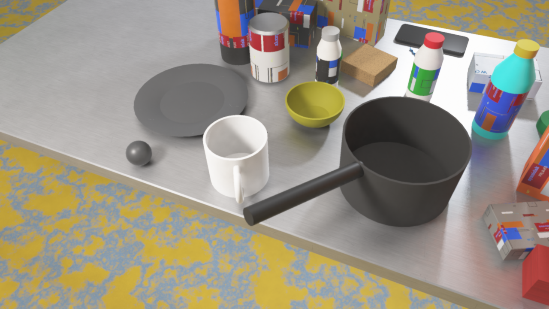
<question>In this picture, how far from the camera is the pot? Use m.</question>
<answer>0.681 meters</answer>
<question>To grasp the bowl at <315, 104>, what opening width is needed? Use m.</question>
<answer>0.1 meters</answer>
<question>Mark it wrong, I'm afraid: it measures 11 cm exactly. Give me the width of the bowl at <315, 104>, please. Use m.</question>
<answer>0.11 meters</answer>
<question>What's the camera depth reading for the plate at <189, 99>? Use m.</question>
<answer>0.862 meters</answer>
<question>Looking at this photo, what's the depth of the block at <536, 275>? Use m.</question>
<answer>0.541 meters</answer>
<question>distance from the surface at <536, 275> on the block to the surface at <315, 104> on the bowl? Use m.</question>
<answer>0.465 meters</answer>
